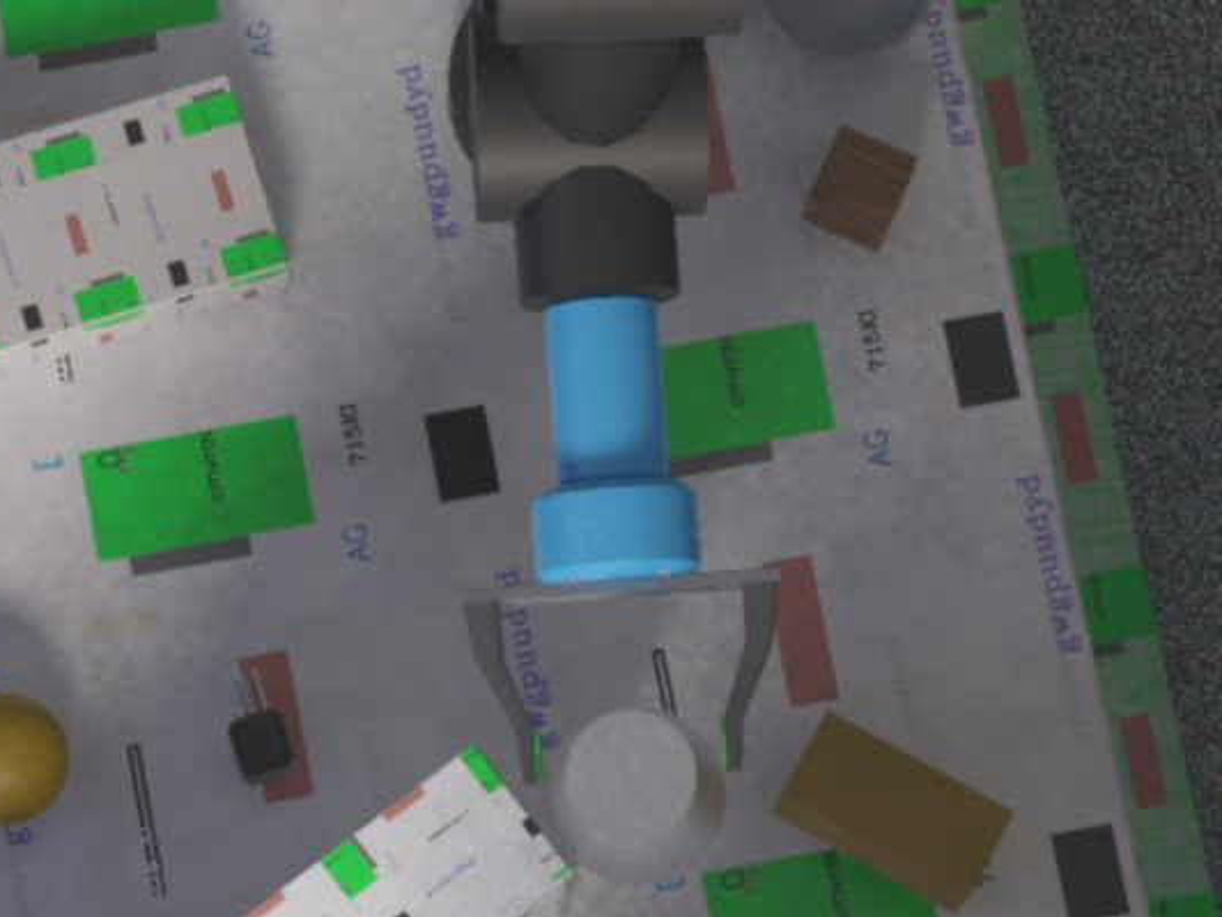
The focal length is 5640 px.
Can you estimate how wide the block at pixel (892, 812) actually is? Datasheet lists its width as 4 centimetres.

4 centimetres

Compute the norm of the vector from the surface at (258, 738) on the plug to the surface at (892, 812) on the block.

22 centimetres

